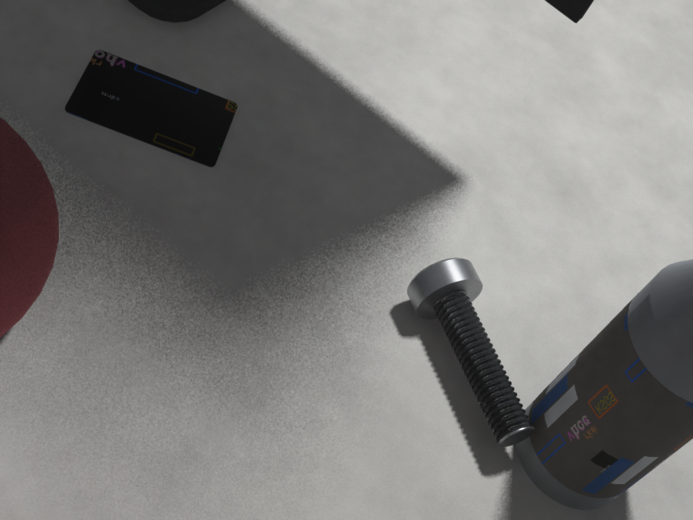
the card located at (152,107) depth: 0.596 meters
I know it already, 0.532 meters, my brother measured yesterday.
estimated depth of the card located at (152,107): 0.532 meters
